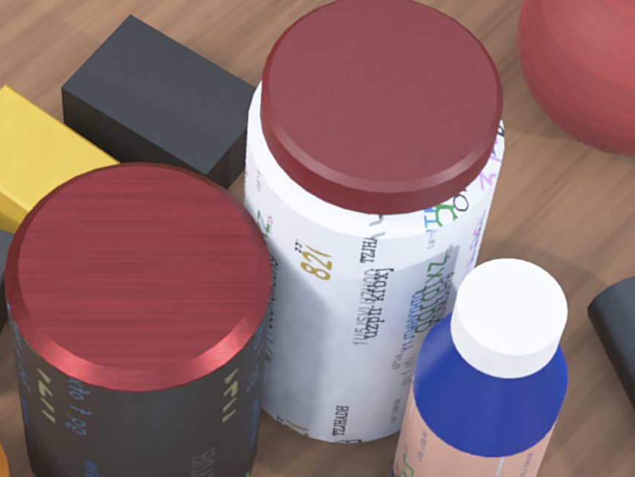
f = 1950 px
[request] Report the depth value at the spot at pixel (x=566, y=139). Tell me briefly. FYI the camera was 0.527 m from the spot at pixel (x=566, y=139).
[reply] It's 0.527 m, as stated.
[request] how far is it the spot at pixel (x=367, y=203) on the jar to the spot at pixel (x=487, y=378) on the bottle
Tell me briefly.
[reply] It comes to 0.046 m.
